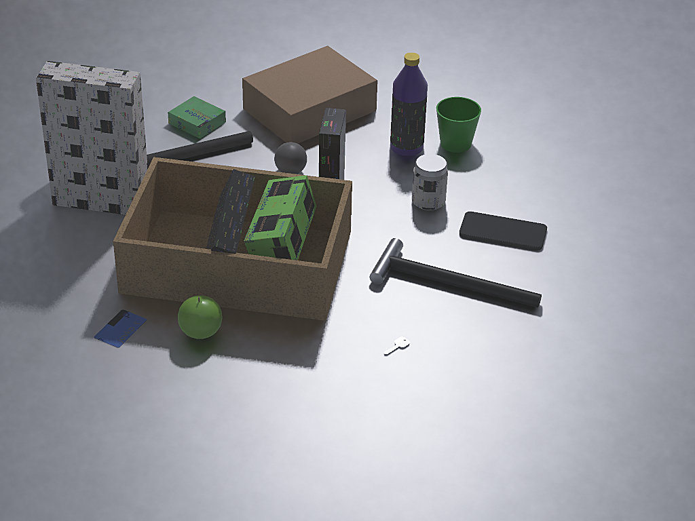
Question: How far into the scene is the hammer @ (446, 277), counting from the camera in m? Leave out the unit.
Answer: 2.67

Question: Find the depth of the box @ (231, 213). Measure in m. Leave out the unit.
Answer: 2.59

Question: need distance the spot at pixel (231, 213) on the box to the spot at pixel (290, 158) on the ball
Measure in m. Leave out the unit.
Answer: 0.34

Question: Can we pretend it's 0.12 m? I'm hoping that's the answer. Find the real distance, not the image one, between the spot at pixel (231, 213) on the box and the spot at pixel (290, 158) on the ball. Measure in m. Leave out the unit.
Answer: 0.34

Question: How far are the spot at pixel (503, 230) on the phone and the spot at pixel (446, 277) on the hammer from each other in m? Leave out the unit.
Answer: 0.19

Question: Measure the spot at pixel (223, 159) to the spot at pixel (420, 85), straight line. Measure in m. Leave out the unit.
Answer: 0.43

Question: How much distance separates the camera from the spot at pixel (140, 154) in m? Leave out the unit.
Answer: 2.76

